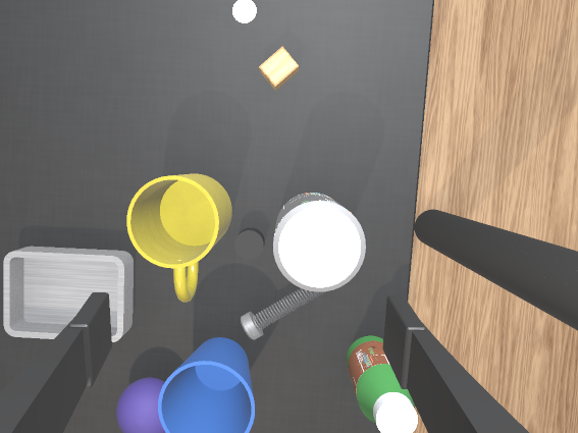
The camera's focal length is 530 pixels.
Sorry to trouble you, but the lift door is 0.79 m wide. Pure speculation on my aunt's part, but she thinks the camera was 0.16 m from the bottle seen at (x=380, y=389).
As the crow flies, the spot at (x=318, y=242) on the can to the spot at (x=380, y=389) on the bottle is 0.13 m.
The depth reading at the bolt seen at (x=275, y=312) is 0.49 m.
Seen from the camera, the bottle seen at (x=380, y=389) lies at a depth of 0.41 m.
